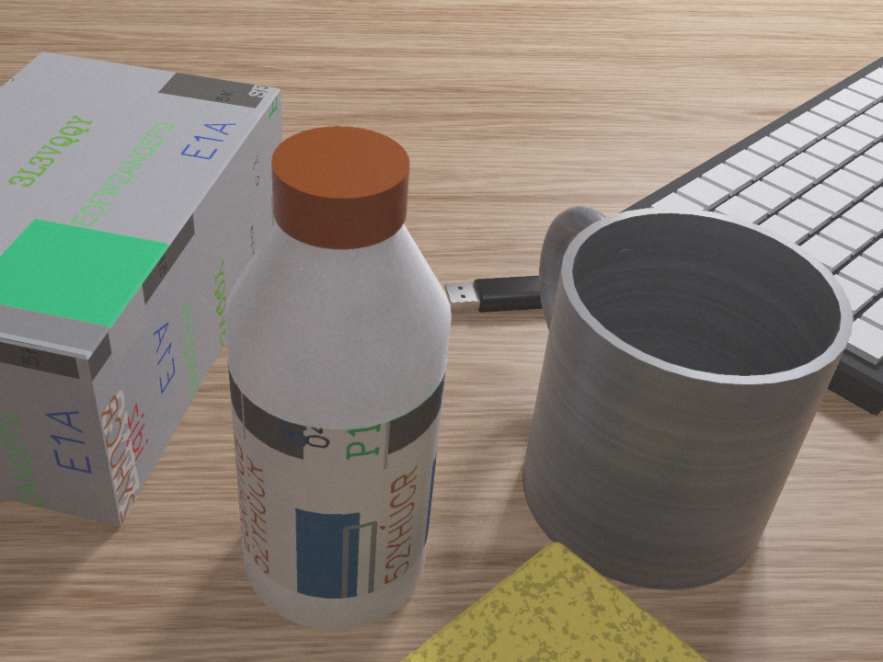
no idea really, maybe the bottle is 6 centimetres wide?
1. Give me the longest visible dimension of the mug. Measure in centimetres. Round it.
~11 centimetres
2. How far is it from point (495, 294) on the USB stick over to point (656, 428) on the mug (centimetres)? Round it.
~14 centimetres
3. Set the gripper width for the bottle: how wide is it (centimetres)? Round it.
~5 centimetres
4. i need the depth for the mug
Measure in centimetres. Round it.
~26 centimetres
